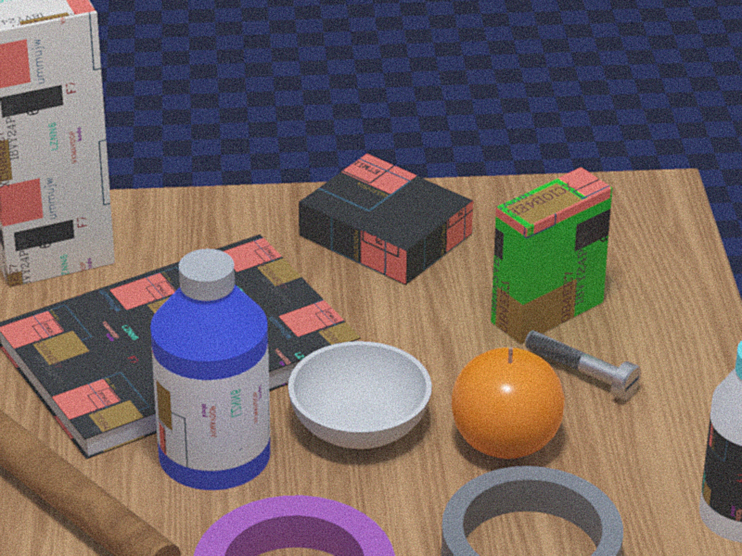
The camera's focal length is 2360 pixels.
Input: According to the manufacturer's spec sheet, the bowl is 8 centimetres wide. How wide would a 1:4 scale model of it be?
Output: 2 centimetres
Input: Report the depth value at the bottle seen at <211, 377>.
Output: around 128 centimetres
